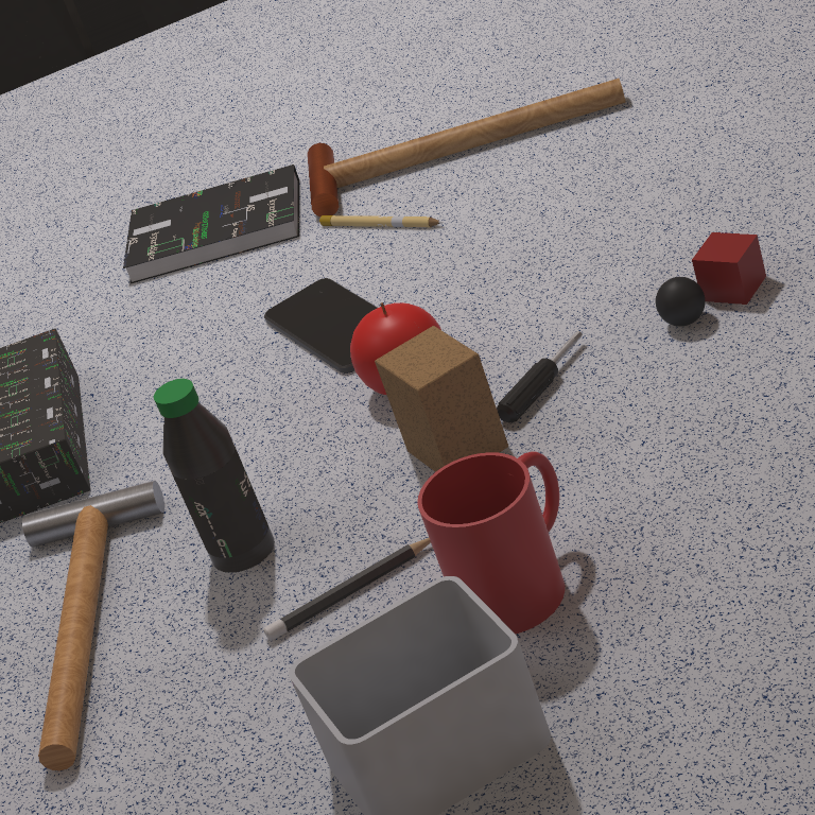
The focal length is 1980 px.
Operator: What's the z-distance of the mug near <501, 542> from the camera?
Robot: 1.31 m
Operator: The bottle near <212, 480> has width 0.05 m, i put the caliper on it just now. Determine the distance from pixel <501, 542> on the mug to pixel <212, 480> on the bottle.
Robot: 0.26 m
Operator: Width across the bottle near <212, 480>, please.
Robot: 0.05 m
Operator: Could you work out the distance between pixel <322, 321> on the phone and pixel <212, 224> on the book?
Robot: 0.25 m
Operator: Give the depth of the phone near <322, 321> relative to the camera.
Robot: 1.79 m
